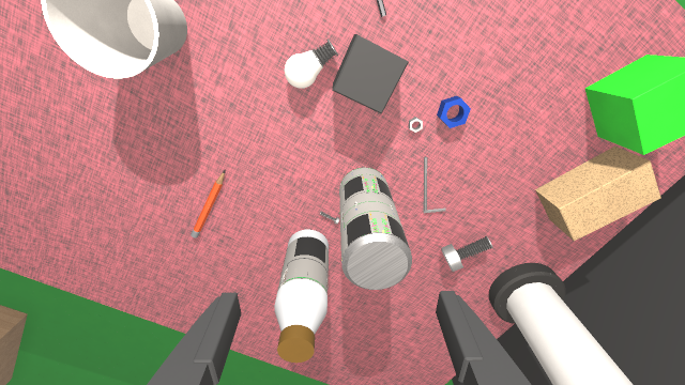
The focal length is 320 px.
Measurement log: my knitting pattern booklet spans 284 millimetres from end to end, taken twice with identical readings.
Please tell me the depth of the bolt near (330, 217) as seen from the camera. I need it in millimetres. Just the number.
370
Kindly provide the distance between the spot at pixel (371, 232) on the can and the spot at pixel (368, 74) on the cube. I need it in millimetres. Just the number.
128
